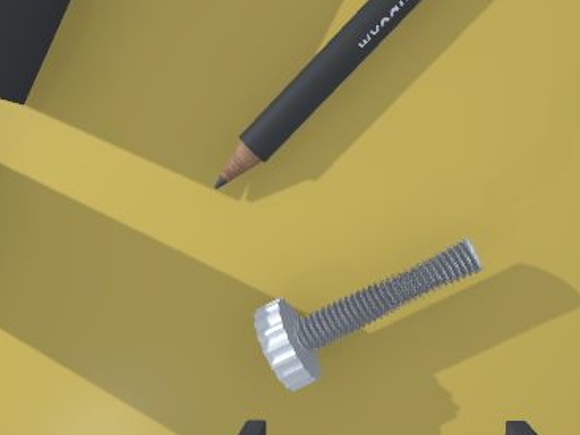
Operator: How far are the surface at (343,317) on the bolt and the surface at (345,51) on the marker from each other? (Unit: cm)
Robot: 10.7
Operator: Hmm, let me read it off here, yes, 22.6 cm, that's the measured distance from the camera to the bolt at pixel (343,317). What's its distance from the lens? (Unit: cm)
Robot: 22.6
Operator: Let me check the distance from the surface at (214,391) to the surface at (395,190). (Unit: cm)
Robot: 12.6
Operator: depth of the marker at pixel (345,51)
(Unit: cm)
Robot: 23.3
